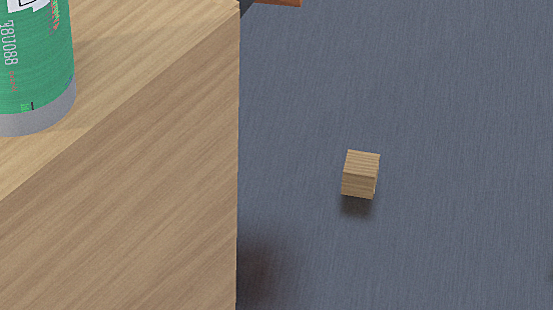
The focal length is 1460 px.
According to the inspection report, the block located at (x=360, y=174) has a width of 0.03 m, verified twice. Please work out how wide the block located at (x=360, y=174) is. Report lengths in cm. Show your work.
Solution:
Physical size = 3.0 cm, as given
There's nothing to calculate: the width is 3.0 cm.
